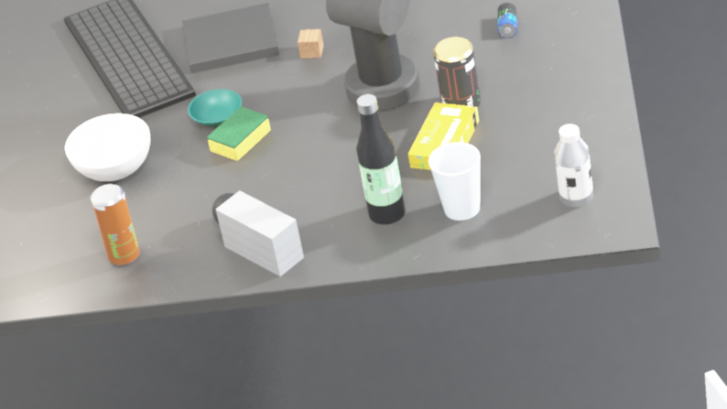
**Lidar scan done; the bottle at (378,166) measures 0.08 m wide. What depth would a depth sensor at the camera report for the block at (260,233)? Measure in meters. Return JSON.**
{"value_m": 5.07}

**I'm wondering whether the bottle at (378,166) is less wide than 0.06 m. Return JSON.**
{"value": false}

